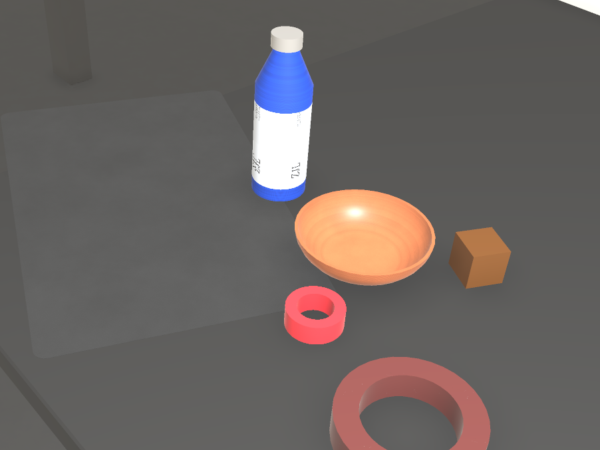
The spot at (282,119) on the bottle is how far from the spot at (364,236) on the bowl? My estimate is 13.8 cm.
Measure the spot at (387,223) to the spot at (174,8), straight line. 243.1 cm
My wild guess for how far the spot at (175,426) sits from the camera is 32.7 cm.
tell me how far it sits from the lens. The spot at (175,426) sits about 58.9 cm away.
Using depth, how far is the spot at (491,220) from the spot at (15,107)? Looks like 187.9 cm.
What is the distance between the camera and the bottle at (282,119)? It's roughly 76.6 cm from the lens.
